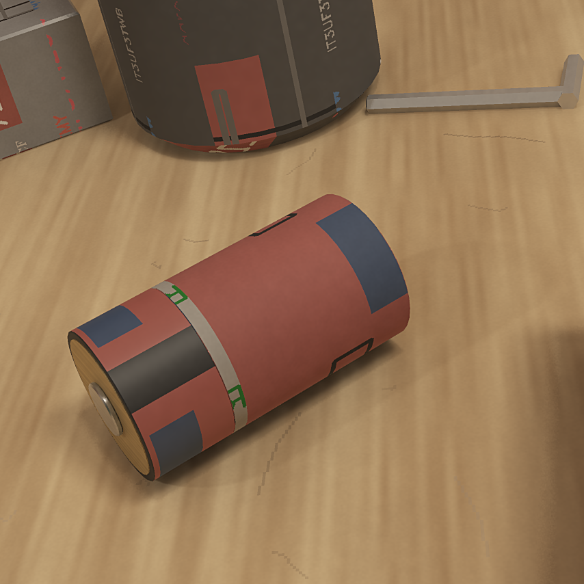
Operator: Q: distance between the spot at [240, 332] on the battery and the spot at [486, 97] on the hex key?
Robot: Straight line: 0.132 m.
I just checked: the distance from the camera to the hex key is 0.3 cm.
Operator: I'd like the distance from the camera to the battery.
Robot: The depth is 0.202 m.
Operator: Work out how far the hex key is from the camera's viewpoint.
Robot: About 0.298 m, going by the photo. Is 0.3 cm a typo?
